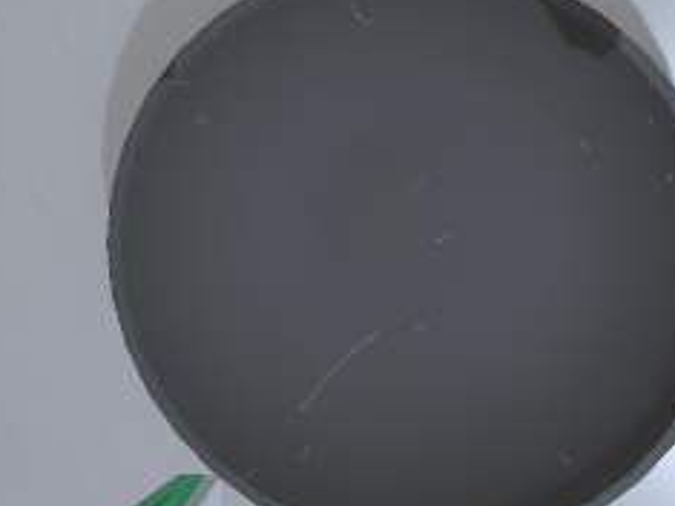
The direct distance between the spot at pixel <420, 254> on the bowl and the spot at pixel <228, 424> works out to 6 cm.
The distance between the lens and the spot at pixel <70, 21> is 26 cm.
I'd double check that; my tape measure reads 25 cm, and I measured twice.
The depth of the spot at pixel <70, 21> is 25 cm.
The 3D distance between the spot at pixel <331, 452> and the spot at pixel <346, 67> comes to 9 cm.
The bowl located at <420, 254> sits 24 cm from the camera.
